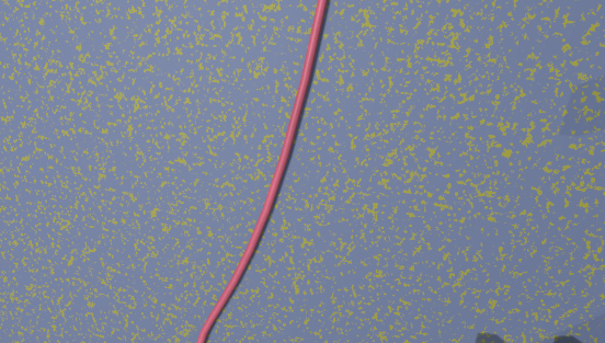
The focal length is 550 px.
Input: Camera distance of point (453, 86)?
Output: 210mm
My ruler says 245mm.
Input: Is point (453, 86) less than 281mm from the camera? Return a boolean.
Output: true
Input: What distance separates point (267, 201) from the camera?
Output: 268mm
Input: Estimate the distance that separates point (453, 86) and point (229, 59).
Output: 104mm
